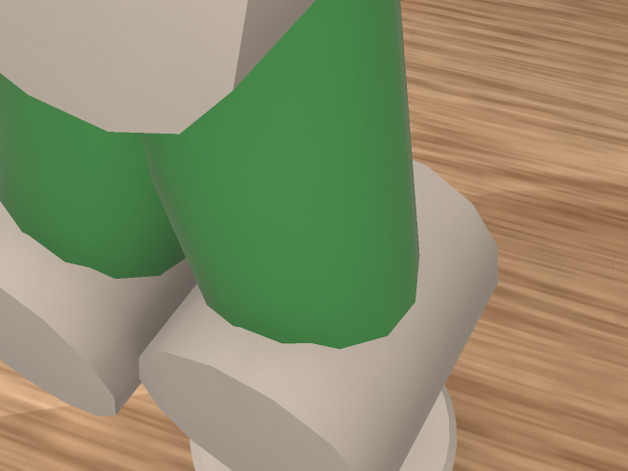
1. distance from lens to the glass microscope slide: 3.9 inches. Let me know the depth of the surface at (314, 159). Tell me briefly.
Estimated at 6.9 inches.
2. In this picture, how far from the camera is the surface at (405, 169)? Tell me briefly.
Around 8.1 inches.
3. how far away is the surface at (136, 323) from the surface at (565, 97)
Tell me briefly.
15.1 inches
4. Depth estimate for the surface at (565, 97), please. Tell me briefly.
It's 21 inches away.
